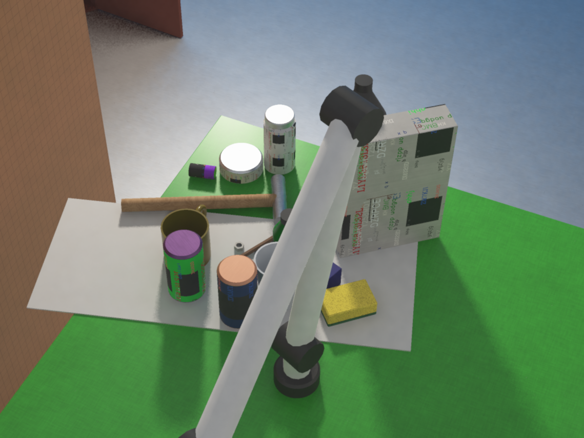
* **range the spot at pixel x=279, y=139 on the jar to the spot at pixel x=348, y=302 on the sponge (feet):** 1.2
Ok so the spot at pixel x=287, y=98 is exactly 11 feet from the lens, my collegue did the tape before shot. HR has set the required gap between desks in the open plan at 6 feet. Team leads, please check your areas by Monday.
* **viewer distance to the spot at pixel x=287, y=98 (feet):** 11
